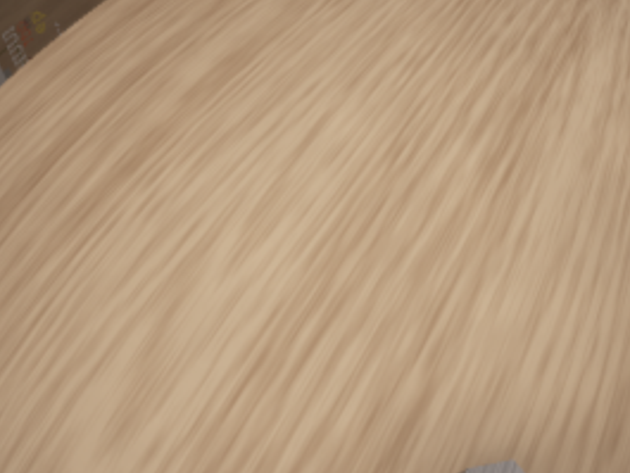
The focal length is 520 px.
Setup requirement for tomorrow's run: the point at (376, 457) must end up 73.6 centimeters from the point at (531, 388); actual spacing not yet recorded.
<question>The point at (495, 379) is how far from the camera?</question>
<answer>20.6 centimeters</answer>
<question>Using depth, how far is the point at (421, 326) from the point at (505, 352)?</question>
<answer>3.9 centimeters</answer>
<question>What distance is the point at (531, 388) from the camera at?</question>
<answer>20.2 centimeters</answer>
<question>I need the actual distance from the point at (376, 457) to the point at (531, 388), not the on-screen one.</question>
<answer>7.4 centimeters</answer>
